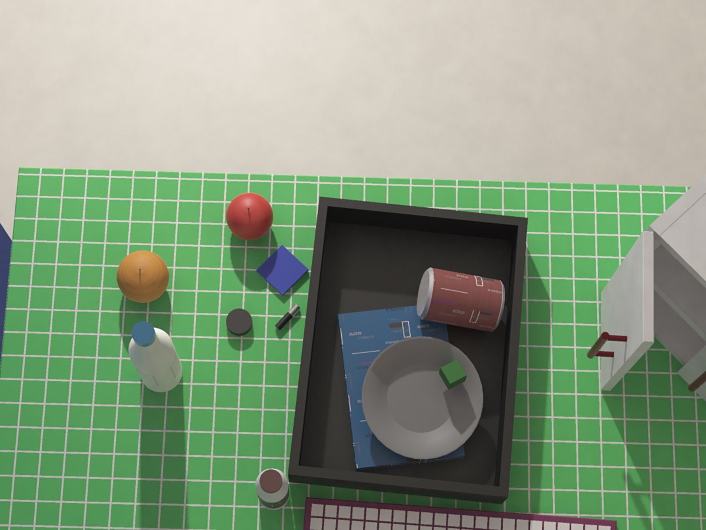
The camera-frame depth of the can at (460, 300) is 2.1 m.
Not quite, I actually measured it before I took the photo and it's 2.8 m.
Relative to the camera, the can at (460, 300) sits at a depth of 2.8 m.
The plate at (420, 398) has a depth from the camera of 2.8 m.
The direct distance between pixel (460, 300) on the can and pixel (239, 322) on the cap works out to 0.4 m.
